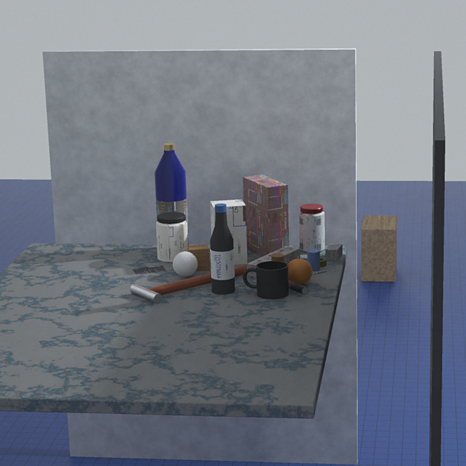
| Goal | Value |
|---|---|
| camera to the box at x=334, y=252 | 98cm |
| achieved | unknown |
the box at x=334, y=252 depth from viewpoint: 380cm.
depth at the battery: 353cm.
